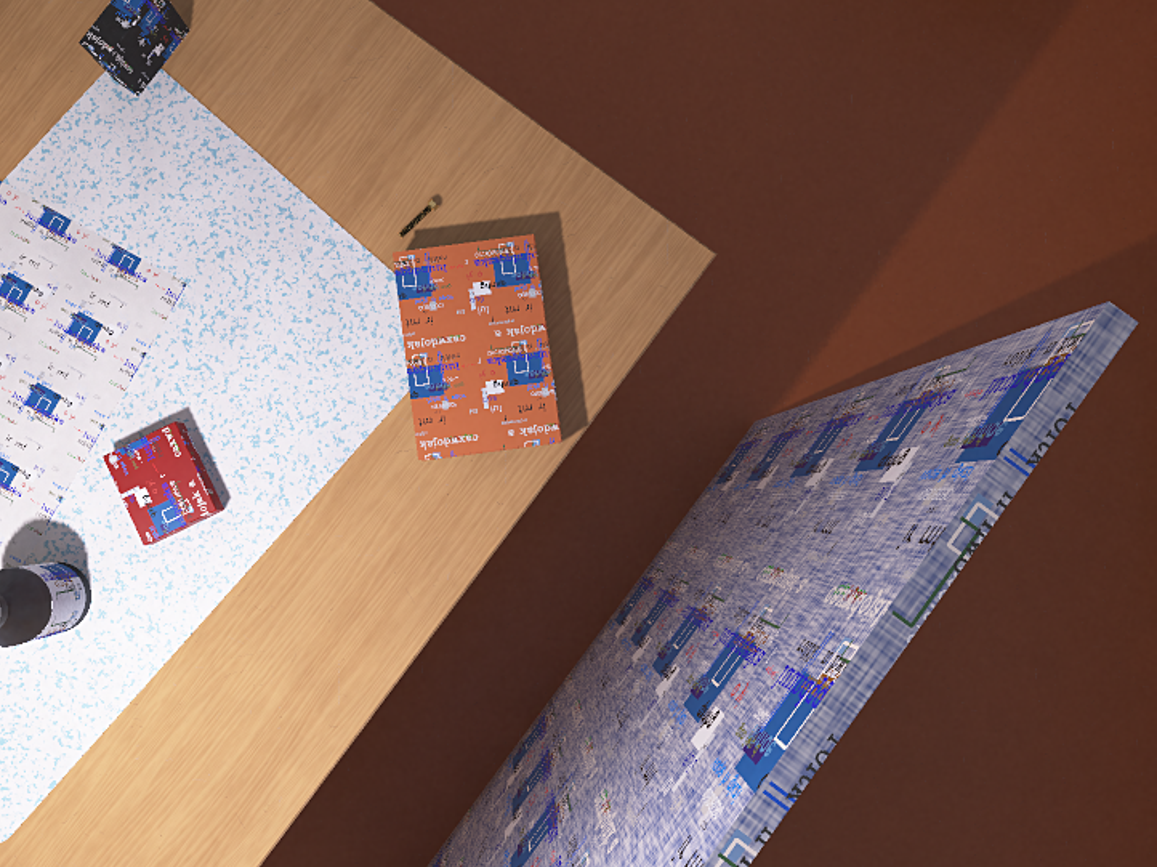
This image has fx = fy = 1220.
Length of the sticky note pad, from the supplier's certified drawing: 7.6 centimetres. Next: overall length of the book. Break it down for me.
Depth ≈ 103.1 cm
Endpoints: (463, 244), (490, 451)
Apparent span = √((490 − 463)² + (451 − 244)²) = 209 px
Physical span = depth × apparent span / focal length = 103.1 × 209 / 1220 = 17.7 cm
